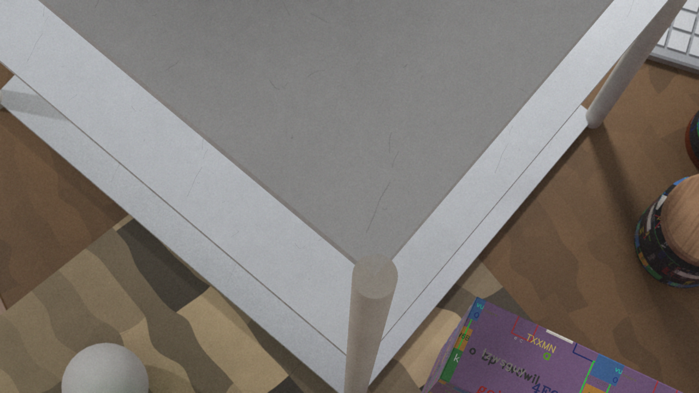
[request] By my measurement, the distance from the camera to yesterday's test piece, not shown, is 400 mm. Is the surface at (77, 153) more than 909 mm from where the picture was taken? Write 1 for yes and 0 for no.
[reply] 1
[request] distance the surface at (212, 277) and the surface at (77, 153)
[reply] approx. 154 mm
